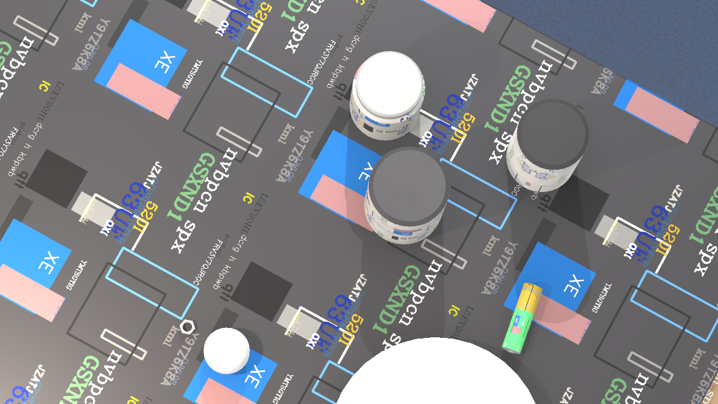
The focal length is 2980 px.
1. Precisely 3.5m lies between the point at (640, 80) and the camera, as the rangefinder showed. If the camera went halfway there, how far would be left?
1.75m
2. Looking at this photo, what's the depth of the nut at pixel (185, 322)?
2.76m
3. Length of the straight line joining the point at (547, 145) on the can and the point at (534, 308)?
0.17m
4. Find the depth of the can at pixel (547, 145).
2.68m
